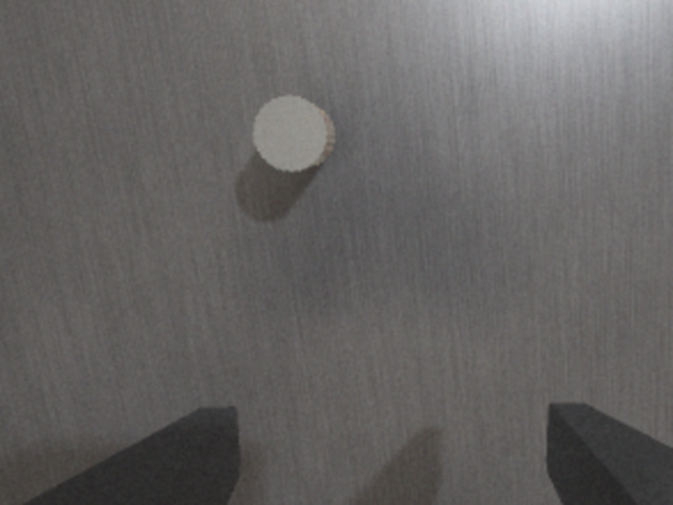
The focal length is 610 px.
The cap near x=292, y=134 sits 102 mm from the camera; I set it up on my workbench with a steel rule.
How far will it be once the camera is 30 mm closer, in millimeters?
It works out to 72 mm.
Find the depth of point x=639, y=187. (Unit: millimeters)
The depth is 119 mm.
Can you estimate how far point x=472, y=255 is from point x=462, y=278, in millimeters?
I get 5 mm.
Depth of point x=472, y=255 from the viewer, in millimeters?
124 mm from the camera.
